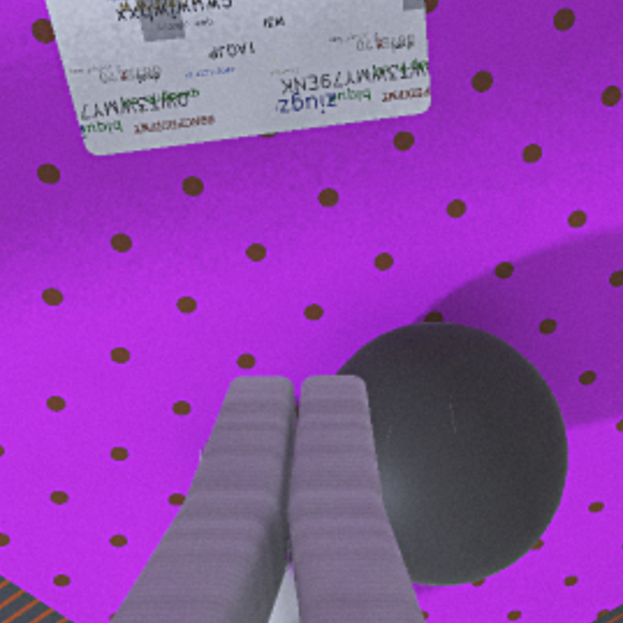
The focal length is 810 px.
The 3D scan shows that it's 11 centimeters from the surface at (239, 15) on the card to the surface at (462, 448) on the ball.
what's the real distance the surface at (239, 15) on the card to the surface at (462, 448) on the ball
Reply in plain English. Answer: The surface at (239, 15) on the card and the surface at (462, 448) on the ball are 11 centimeters apart.
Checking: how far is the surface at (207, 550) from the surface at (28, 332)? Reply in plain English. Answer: Going straight from the surface at (207, 550) to the surface at (28, 332) covers 16.1 centimeters.
